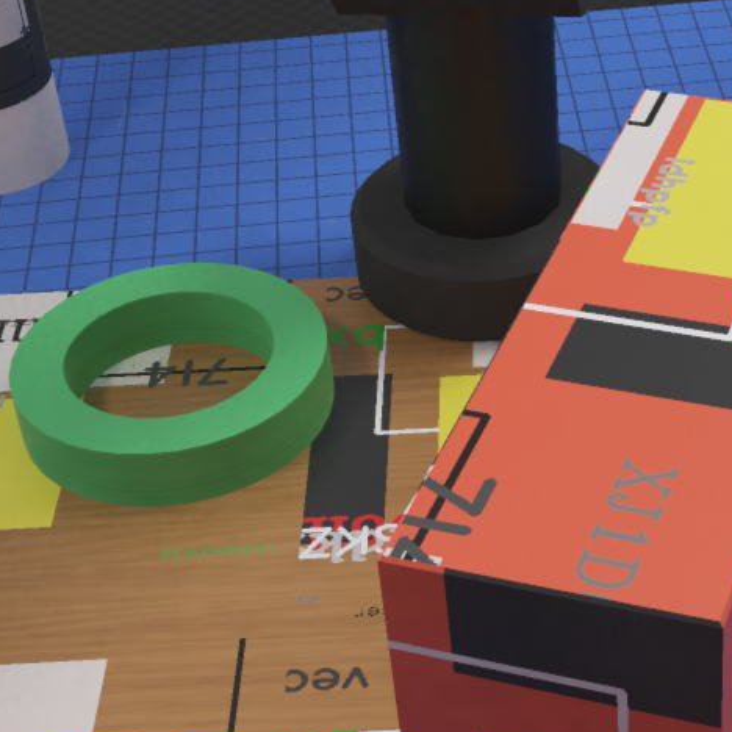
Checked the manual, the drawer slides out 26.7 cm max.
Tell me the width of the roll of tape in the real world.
roughly 11.1 cm
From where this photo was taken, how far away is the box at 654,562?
roughly 33.9 cm
